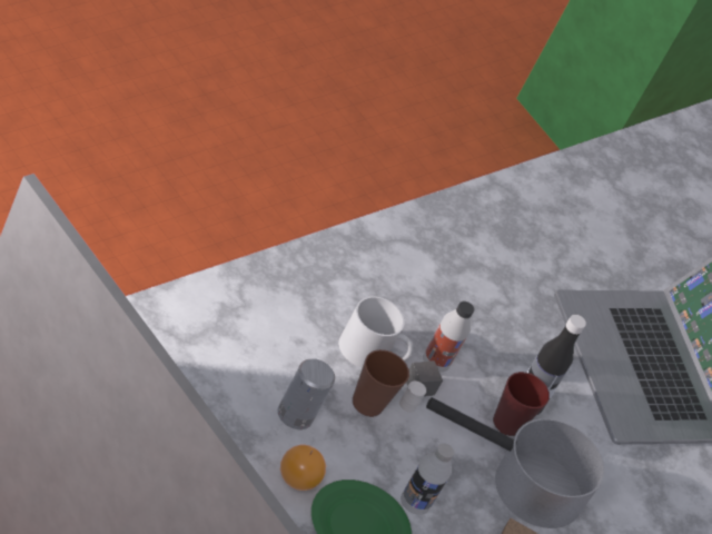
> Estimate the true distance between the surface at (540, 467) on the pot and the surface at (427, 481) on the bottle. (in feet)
1ft
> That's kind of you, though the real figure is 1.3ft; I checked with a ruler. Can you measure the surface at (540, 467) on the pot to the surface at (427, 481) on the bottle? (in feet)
1.3ft
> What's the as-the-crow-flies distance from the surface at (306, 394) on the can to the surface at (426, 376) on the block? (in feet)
1.2ft
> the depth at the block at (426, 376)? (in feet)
22.2ft
